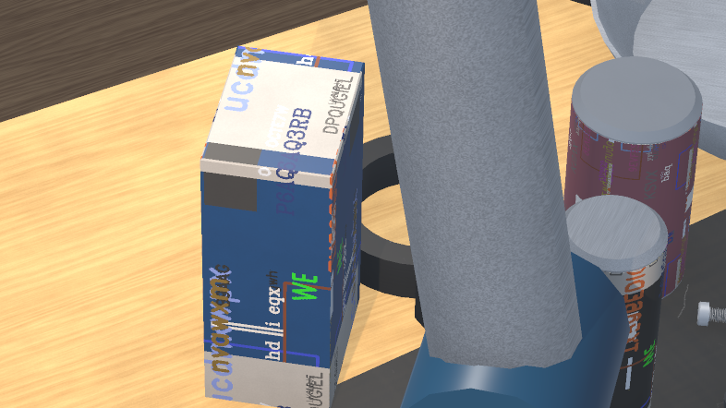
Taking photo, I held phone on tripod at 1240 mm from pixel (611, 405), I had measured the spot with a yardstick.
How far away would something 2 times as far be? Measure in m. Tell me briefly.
That would be 2.48 metres.
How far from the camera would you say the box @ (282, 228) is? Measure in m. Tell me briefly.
The depth is 1.21 metres.
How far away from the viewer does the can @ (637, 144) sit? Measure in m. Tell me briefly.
Depth: 1.26 metres.
